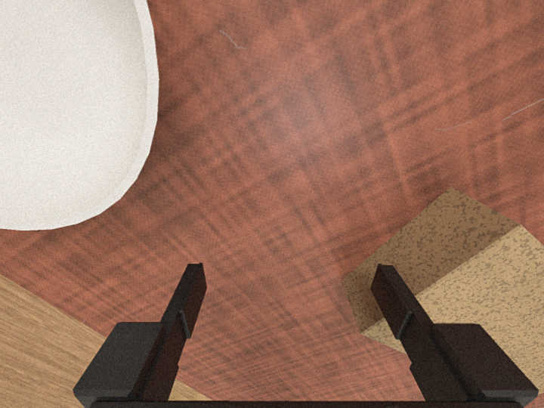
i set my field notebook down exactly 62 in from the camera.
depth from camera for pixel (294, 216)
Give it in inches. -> 4.7
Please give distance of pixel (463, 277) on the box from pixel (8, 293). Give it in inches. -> 94.6
